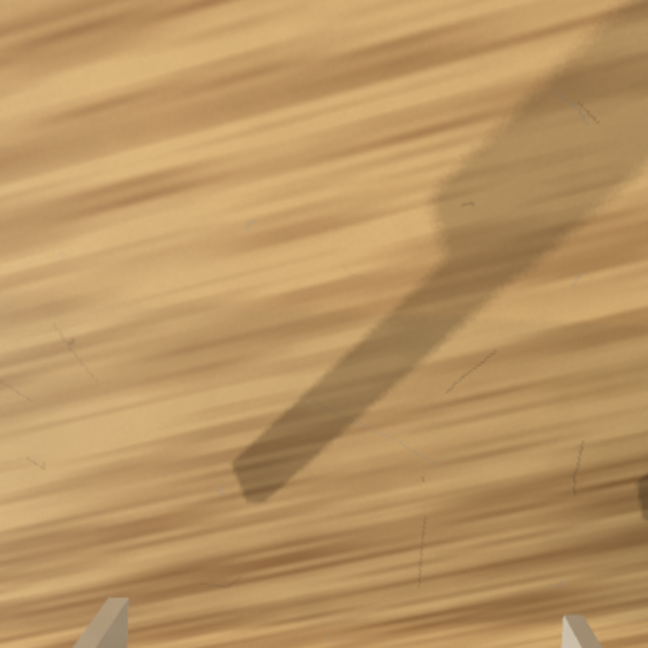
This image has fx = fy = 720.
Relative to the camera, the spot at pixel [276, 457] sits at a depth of 14.6 cm.
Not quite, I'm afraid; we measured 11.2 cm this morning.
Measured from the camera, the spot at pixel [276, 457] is 11.2 cm away.
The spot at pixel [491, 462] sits 11 cm from the camera.
